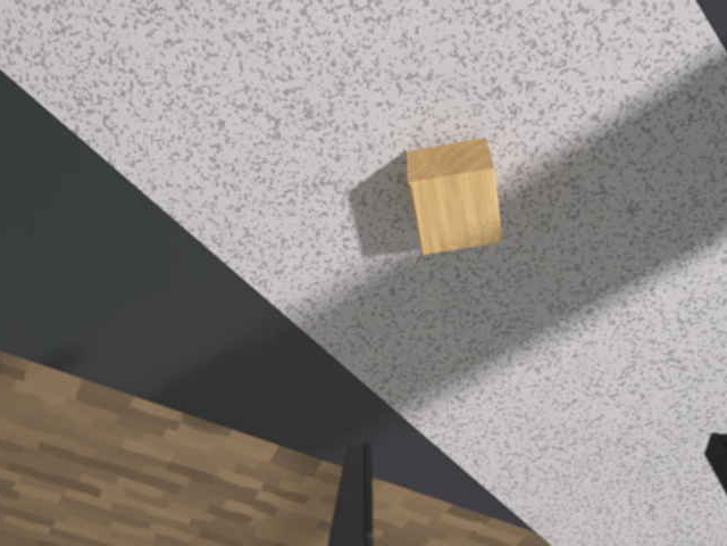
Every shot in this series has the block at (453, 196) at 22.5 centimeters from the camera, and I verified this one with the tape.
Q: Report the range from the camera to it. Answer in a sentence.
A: Seen from the camera, the block at (453, 196) lies at a depth of 22.5 centimeters.
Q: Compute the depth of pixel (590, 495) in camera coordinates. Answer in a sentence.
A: The depth at pixel (590, 495) is 34.2 centimeters.
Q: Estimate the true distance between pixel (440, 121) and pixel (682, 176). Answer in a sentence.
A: The direct distance between pixel (440, 121) and pixel (682, 176) works out to 9.1 centimeters.
